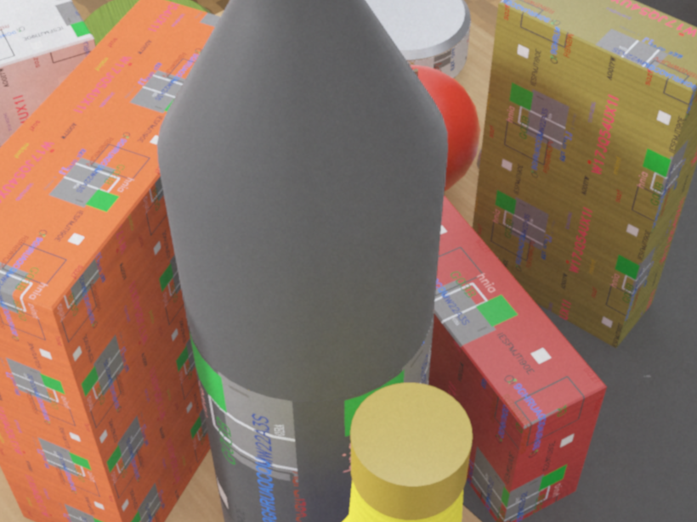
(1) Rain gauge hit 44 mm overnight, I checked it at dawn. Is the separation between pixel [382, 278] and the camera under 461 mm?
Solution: Yep.
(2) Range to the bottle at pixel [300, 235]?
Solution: 319 mm.
